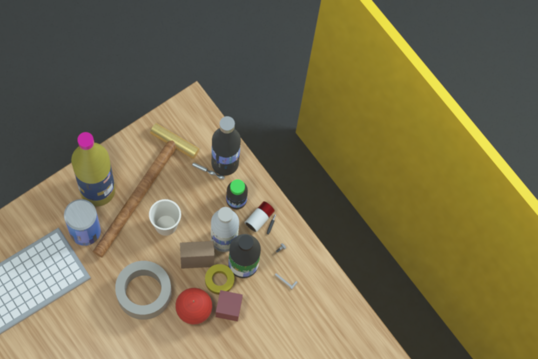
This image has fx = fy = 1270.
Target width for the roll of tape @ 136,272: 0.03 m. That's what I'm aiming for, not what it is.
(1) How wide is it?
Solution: Approx. 0.11 m
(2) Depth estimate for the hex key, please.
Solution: Approx. 2.67 m
